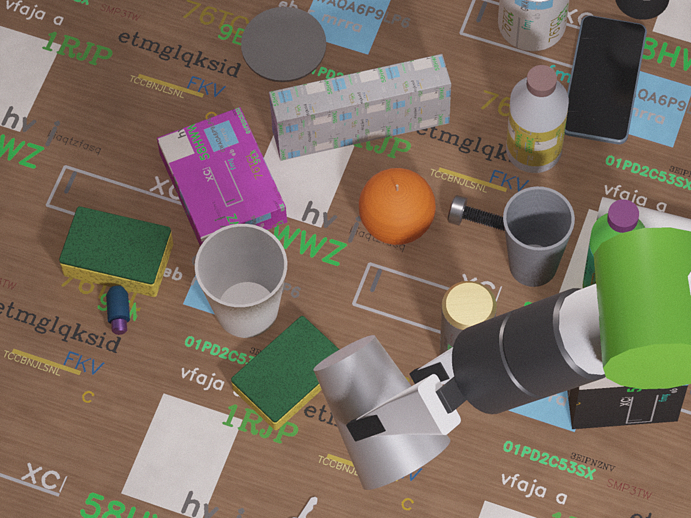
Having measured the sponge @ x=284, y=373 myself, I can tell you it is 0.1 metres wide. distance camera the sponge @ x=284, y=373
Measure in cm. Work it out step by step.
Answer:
True size = 10.0 cm (your figure)
Endpoints: (265, 347), (311, 398)
Apparent size = √((311 - 265)² + (398 - 347)²) = 69 px
Focal length ≈ 2420 px
Depth = focal length × true size / apparent size = 2420 × 10.0 / 69 = 350.7 cm
